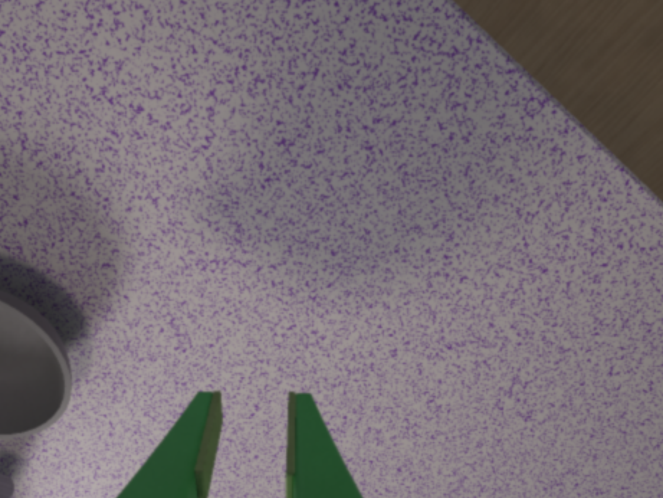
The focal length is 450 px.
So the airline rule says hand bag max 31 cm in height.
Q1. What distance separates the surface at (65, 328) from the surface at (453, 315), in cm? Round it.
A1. 19

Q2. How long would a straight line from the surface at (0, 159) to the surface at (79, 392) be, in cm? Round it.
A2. 13

